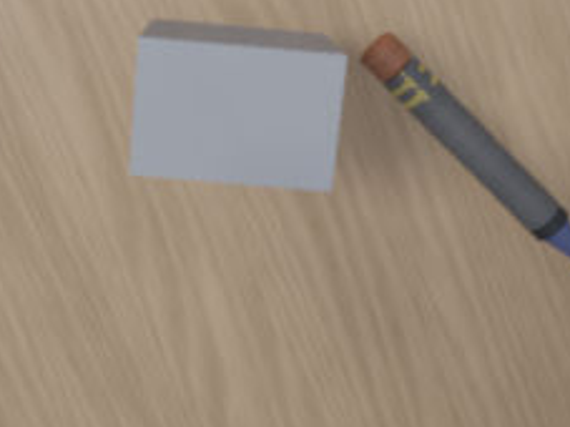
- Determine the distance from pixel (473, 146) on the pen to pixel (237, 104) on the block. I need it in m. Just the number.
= 0.071
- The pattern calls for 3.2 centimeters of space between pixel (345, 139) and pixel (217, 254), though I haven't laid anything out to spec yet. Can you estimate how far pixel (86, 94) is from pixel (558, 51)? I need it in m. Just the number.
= 0.122
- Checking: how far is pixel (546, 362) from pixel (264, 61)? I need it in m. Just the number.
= 0.128
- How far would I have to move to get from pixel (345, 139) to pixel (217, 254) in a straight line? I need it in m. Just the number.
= 0.046
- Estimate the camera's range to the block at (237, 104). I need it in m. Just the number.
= 0.207
